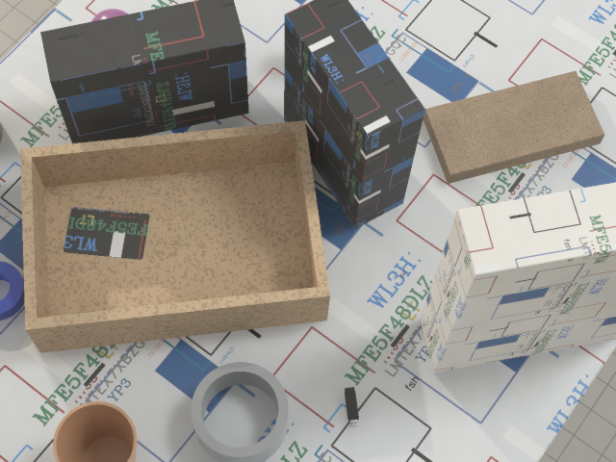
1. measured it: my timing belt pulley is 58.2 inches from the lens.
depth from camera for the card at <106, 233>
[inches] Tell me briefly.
48.3 inches from the camera.
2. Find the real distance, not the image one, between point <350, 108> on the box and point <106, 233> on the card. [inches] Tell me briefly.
Approximately 13 inches.
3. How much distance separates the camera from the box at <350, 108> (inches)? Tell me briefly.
Its depth is about 41.6 inches.
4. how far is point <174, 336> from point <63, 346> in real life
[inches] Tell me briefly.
I get 4.5 inches.
